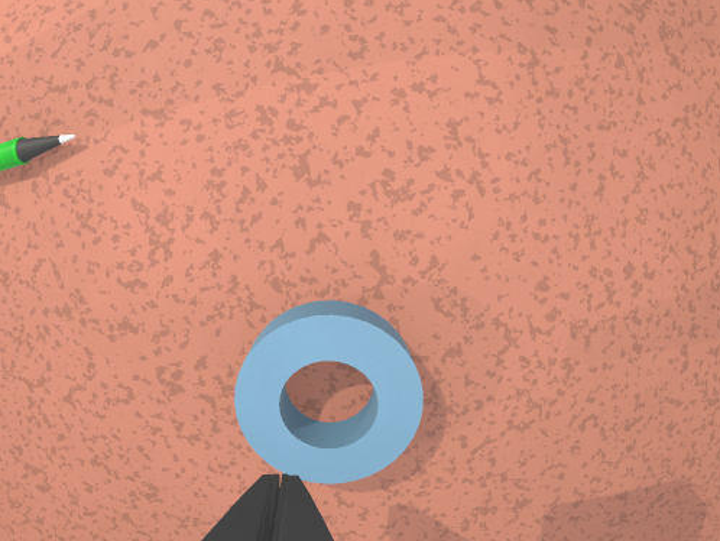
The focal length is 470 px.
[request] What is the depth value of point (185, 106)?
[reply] 14 centimetres
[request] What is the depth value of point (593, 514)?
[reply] 18 centimetres
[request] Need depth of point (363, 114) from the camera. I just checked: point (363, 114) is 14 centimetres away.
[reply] 14 centimetres
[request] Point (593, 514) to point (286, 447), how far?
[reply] 14 centimetres
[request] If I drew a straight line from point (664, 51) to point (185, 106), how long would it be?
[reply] 17 centimetres
